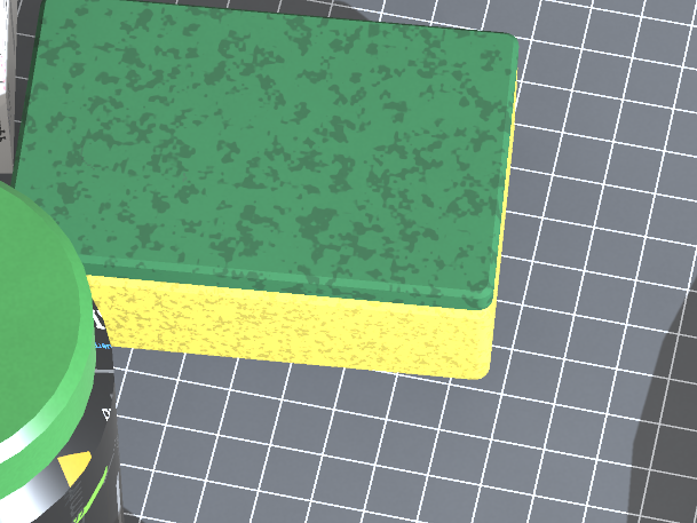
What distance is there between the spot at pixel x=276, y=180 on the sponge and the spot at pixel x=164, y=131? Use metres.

0.022 m.

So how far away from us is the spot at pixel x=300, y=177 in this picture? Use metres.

0.905 m.

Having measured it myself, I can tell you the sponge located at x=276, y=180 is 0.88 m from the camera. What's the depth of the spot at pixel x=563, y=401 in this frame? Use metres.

0.892 m.

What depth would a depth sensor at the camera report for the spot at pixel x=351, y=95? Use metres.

0.889 m.

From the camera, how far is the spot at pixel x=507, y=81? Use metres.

0.891 m.

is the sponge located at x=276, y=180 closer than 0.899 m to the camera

Yes.

